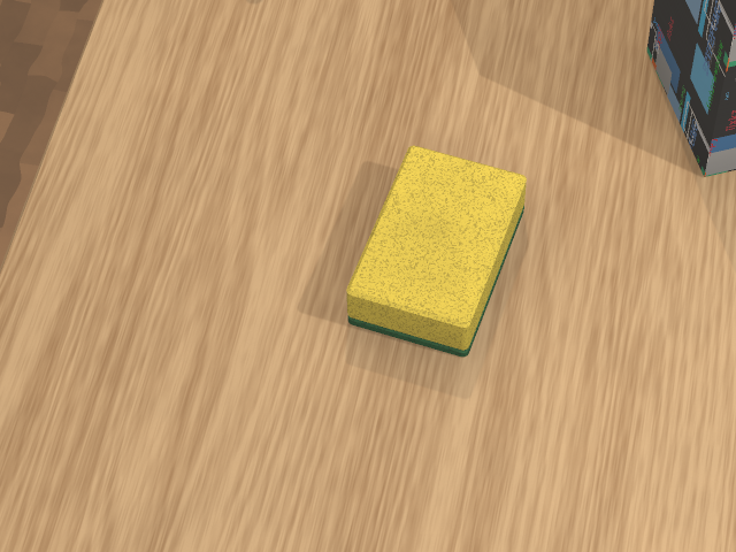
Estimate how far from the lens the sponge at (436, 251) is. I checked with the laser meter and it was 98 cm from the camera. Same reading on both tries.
98 cm.
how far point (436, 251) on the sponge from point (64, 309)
19.4 cm.
